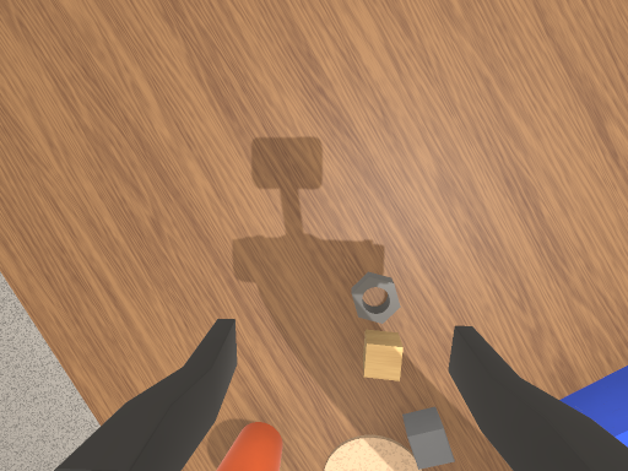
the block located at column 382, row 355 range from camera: 296 millimetres
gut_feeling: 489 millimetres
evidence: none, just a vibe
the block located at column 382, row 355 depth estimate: 296 millimetres
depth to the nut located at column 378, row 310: 309 millimetres
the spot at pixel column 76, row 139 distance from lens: 335 millimetres
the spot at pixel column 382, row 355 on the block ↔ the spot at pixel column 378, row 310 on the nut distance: 38 millimetres
